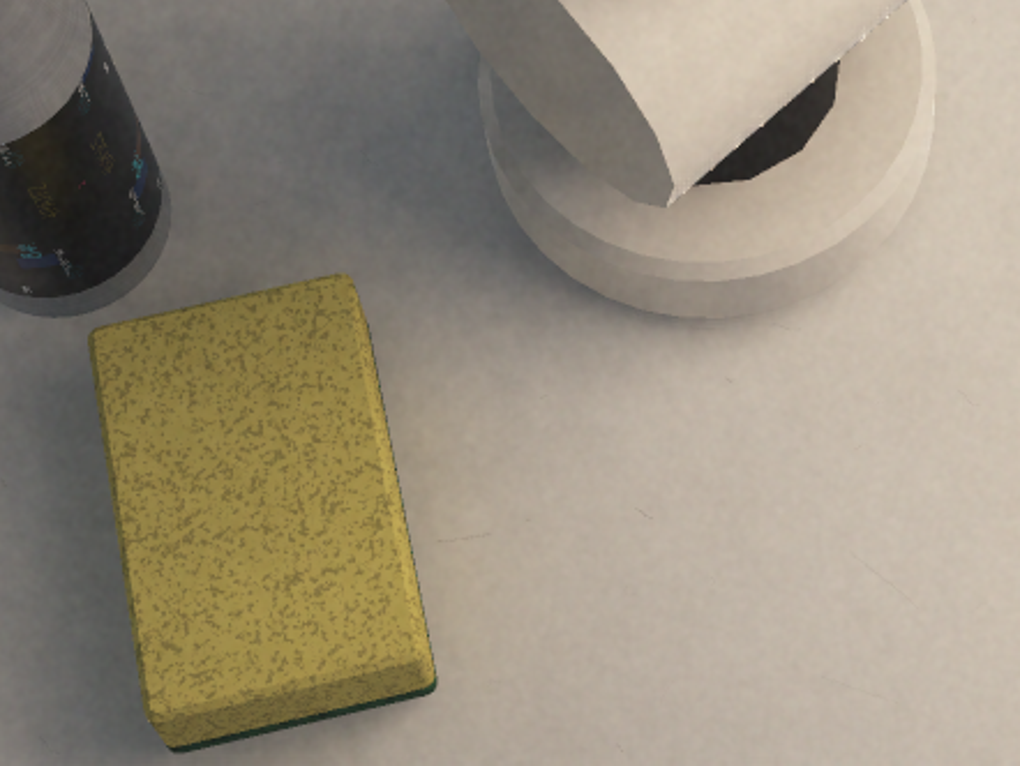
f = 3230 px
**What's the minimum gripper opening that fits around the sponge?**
76 millimeters.

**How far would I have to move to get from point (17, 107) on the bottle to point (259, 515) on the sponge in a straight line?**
131 millimeters.

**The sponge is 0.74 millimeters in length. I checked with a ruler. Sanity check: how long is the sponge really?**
That 0.74 millimeters doesn't fit this picture. I'd estimate 118 millimeters.

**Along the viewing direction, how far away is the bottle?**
816 millimeters.

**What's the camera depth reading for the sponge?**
863 millimeters.

